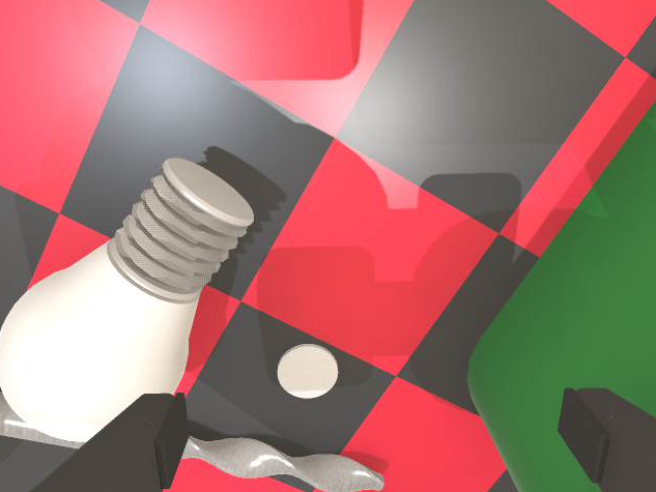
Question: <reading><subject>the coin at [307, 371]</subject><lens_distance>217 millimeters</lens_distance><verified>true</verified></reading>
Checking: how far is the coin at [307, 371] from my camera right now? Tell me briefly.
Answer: Using the given value, 217 millimeters.

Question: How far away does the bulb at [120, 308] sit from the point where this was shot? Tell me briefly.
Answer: 150 millimeters from the camera.

